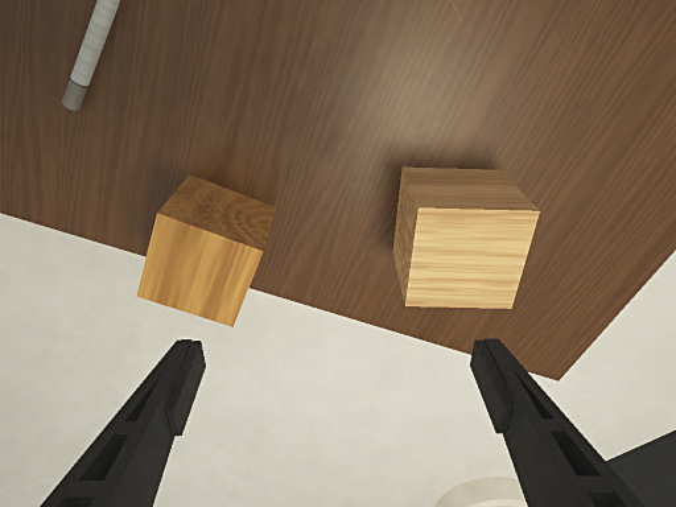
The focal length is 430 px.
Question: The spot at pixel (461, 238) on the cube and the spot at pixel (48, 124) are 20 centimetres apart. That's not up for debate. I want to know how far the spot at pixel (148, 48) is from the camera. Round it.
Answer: 19 centimetres.

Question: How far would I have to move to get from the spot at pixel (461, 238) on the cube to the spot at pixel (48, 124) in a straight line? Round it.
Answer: 20 centimetres.

